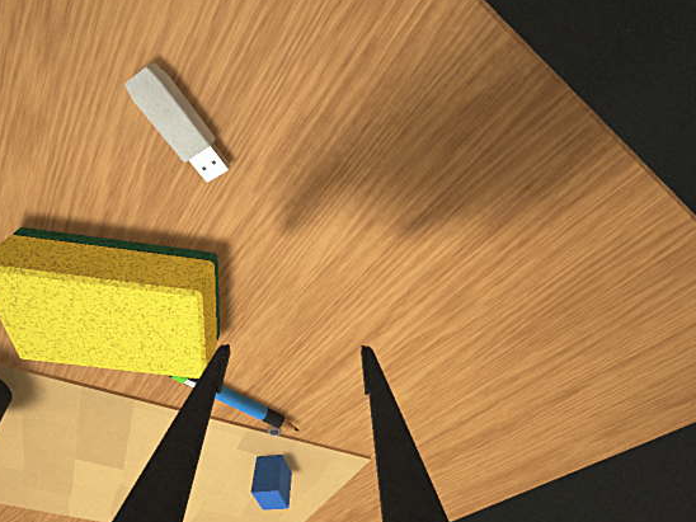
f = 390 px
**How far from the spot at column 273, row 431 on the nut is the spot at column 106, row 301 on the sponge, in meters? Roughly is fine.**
0.17

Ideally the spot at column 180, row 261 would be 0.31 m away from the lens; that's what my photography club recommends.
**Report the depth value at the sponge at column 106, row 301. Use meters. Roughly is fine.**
0.17

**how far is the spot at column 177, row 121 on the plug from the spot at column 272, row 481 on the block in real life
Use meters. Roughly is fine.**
0.27

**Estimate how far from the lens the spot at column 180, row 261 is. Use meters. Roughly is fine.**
0.18

